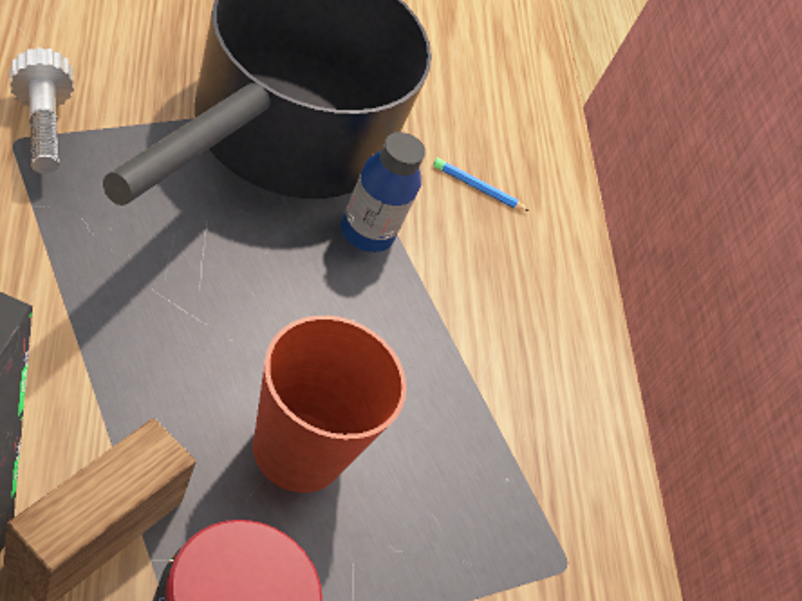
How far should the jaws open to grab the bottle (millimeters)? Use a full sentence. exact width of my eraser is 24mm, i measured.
The true width of the bottle is 42mm.
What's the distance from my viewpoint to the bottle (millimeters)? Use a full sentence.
The camera depth at the bottle is 821mm.
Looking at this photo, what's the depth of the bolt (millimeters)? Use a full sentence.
The bolt is at a depth of 846mm.
